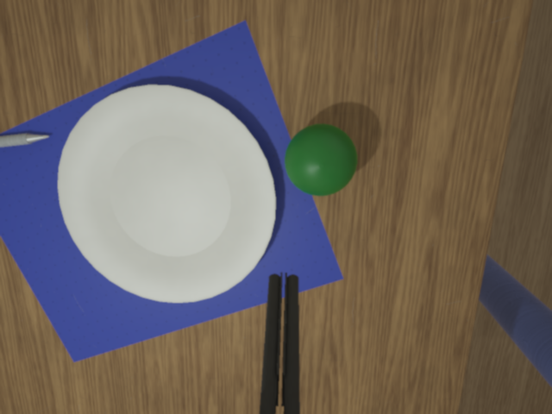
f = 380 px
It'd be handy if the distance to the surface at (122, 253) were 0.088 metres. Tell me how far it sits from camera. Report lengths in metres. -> 0.454
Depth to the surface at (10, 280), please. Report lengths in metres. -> 0.492
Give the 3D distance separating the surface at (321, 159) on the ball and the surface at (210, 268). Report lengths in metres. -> 0.194
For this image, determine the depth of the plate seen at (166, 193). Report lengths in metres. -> 0.435
